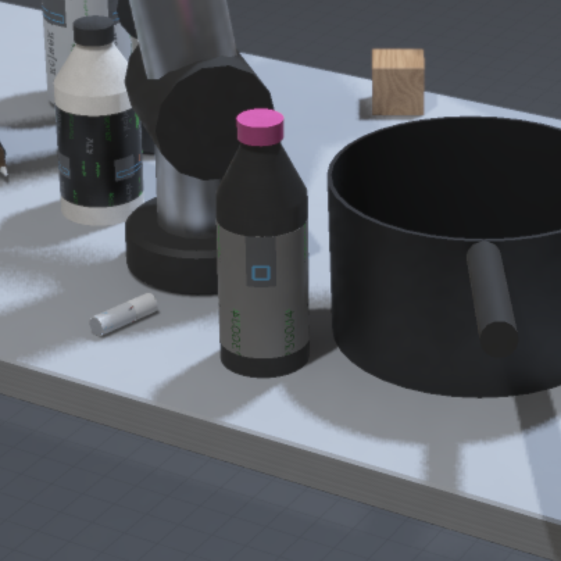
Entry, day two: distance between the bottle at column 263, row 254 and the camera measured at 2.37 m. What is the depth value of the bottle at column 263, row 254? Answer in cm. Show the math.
Distance ≈ 237.0 cm (as stated)
So the depth is 237.0 cm.
